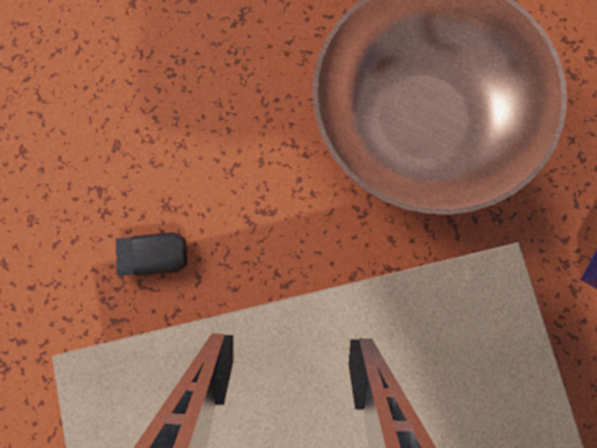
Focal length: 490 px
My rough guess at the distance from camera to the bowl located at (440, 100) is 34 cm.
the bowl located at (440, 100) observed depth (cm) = 33
